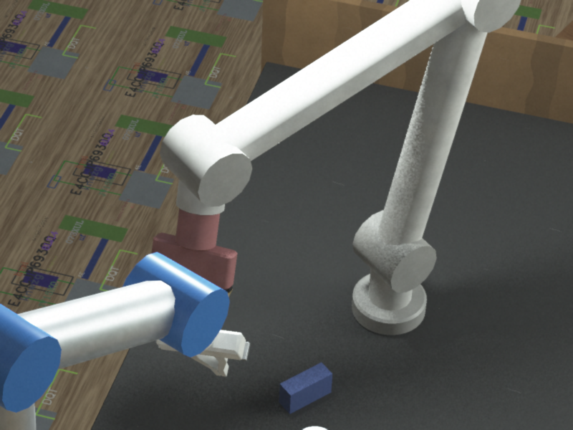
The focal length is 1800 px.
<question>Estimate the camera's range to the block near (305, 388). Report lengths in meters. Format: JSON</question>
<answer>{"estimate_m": 2.79}</answer>
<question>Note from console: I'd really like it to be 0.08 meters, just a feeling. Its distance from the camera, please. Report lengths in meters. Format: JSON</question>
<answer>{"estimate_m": 2.79}</answer>
